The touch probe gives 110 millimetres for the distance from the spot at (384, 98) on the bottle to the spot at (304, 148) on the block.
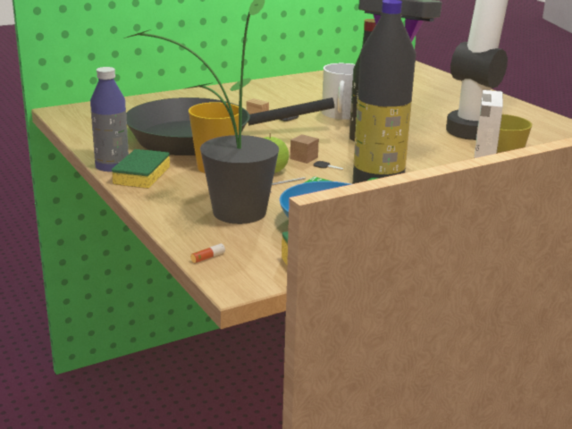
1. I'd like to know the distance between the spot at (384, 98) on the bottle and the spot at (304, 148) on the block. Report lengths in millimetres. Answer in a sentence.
It comes to 110 millimetres.
